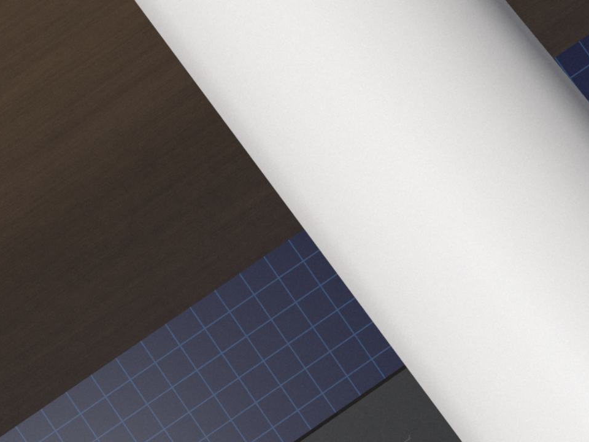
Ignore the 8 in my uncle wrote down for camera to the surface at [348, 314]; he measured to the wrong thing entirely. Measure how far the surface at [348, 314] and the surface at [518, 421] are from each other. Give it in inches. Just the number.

65.1

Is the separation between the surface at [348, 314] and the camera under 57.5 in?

no

